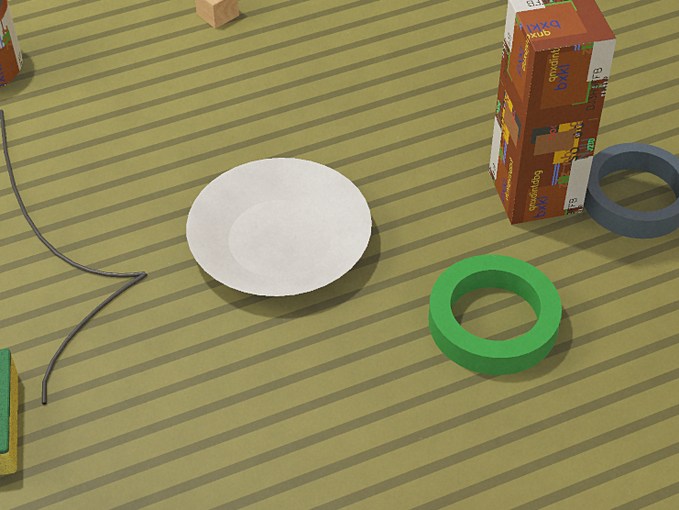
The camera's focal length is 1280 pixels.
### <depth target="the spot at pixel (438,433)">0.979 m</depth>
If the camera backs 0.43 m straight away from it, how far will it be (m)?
1.409

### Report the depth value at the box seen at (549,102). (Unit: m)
1.012

